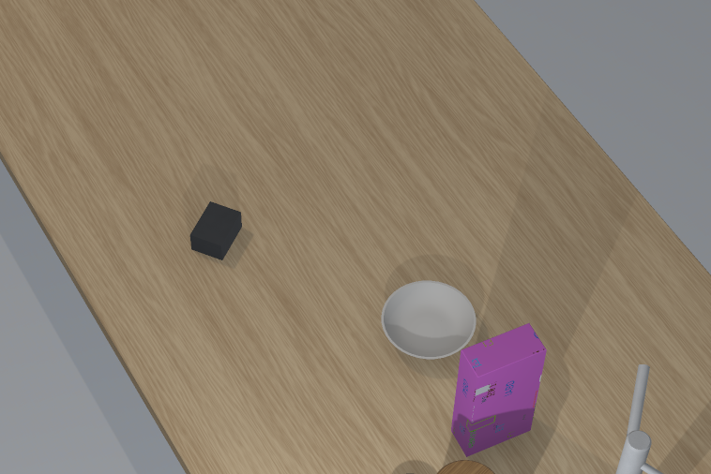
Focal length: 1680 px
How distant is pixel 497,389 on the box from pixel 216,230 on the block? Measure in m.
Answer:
0.46 m
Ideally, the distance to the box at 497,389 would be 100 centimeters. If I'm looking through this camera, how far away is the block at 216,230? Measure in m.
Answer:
2.16 m
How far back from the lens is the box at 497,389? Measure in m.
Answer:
1.9 m
